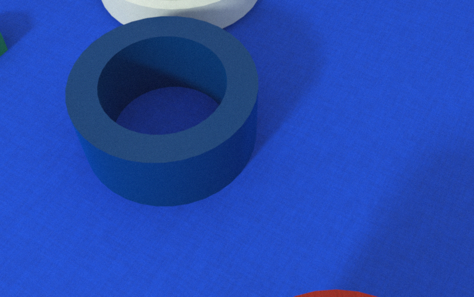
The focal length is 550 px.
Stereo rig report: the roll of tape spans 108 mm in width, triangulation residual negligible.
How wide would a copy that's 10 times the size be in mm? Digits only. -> 1080
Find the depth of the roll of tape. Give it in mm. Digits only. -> 363
